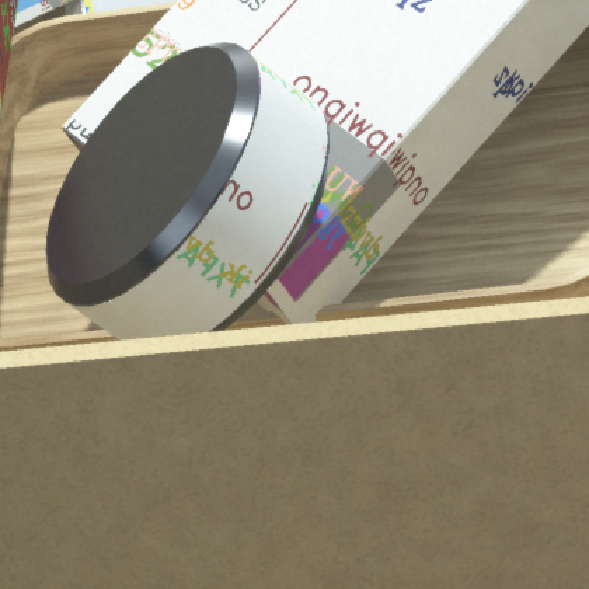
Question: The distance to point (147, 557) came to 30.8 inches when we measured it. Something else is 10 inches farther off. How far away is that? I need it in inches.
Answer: 40.8 inches

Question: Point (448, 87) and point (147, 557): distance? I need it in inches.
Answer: 5.6 inches

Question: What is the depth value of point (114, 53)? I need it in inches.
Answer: 37.7 inches

